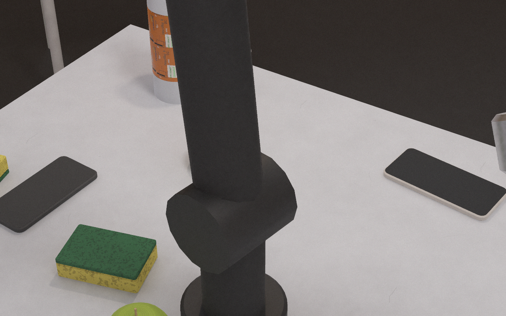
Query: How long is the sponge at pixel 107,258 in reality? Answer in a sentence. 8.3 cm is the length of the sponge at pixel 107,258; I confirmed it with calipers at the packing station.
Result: The true length of the sponge at pixel 107,258, not its pixel size, is 8.3 cm.
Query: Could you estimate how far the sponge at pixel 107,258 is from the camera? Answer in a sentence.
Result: In camera coordinates, the sponge at pixel 107,258 has a depth of 80.6 cm.
